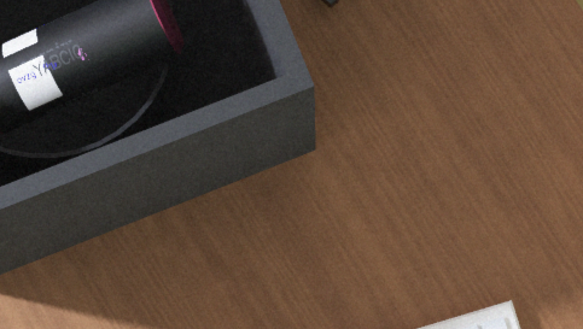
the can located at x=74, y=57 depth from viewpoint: 1.42m
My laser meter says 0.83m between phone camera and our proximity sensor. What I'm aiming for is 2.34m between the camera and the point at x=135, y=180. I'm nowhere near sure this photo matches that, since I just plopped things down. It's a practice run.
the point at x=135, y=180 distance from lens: 1.43m
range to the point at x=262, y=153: 1.52m
